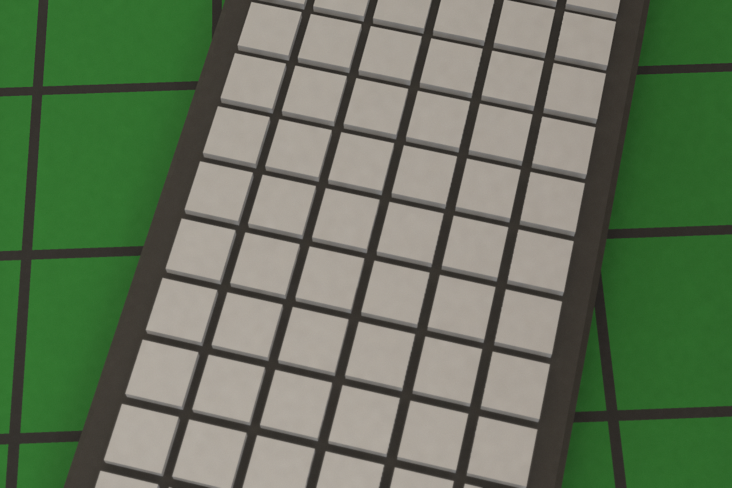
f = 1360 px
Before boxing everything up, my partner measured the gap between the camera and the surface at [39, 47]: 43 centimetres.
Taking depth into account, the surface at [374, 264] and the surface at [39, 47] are 14 centimetres apart.
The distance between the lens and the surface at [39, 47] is 43 centimetres.
